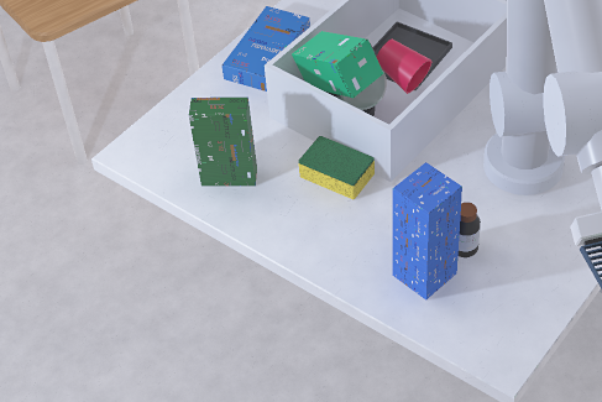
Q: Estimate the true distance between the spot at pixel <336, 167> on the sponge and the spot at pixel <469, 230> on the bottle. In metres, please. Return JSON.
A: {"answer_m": 0.26}
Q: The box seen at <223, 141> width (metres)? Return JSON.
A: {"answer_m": 0.09}
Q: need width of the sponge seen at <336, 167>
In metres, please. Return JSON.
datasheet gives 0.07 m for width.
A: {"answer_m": 0.07}
